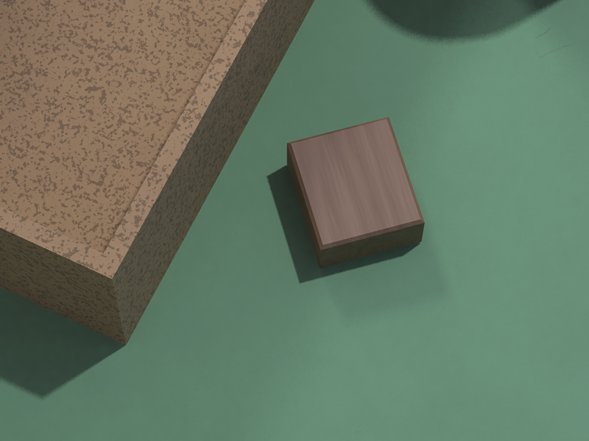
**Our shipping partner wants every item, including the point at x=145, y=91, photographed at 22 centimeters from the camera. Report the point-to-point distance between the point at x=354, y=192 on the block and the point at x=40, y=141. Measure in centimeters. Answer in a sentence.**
The distance is about 13.9 centimeters.

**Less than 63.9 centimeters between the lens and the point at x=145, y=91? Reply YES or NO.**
NO

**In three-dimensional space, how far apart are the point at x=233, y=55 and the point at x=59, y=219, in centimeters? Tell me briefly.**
About 11.1 centimeters apart.

